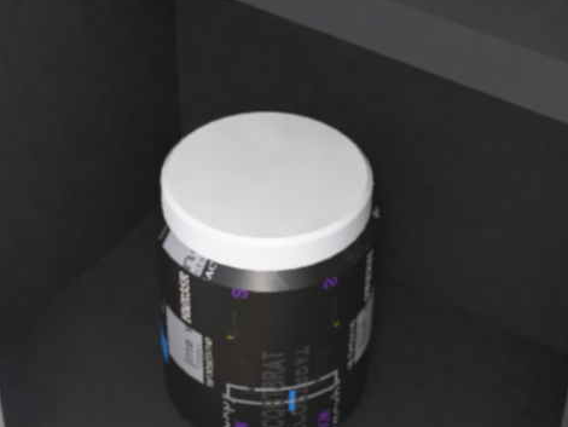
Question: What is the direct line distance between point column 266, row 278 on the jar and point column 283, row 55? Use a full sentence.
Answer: The straight-line distance between point column 266, row 278 on the jar and point column 283, row 55 is 0.136 m.

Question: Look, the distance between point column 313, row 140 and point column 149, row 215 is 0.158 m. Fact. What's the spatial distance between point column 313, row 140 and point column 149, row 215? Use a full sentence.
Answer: The vector from point column 313, row 140 to point column 149, row 215 has a length of 0.158 m.

